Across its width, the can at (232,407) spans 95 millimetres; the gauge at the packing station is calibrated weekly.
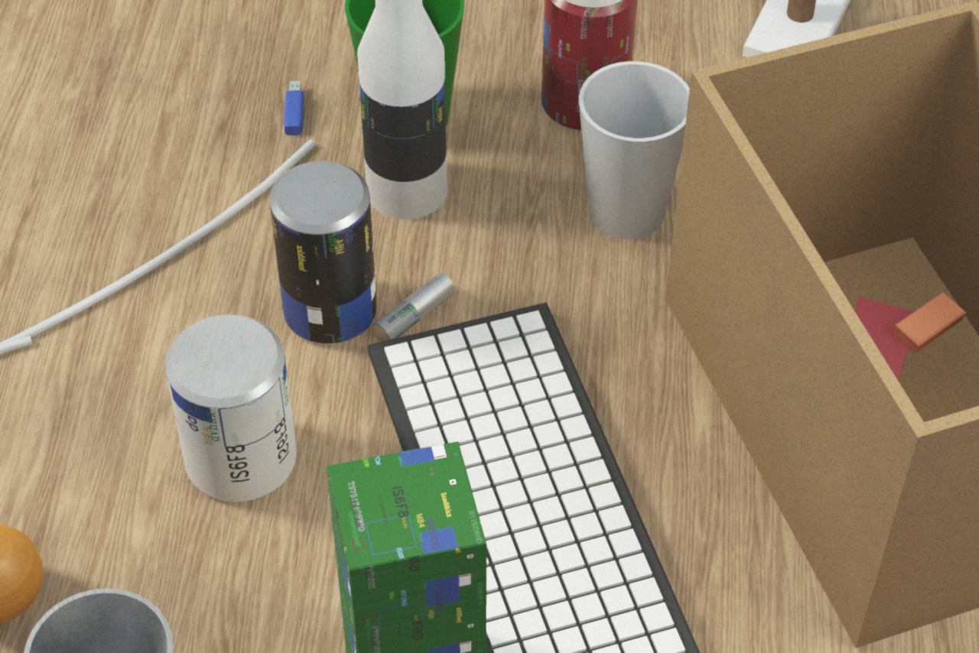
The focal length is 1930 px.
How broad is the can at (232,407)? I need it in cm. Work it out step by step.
Real size = 9.5 cm, as given
No estimate is needed, so the answer is 9.5 cm.
